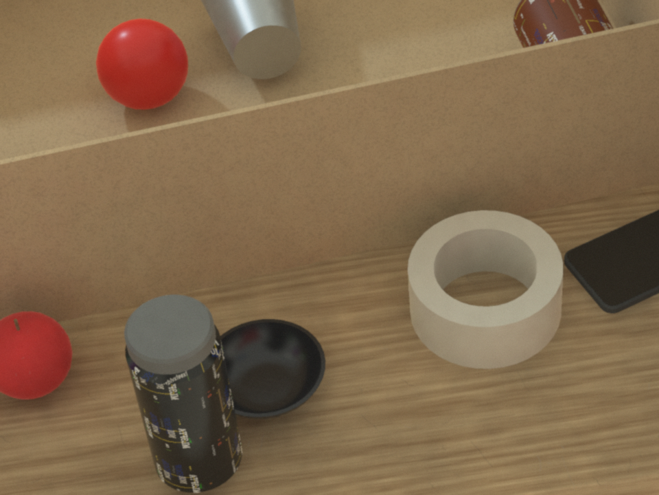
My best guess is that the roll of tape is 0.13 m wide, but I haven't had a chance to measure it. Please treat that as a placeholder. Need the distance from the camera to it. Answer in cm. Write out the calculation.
Actual span ≈ 11.0 cm
Edges: (409, 289), (561, 289)
Apparent span = 561 - 409 = 152 px
Focal length ≈ 1680 px
Distance from the camera = focal length * actual span / apparent span = 1680 * 11.0 / 152 = 121.6 cm
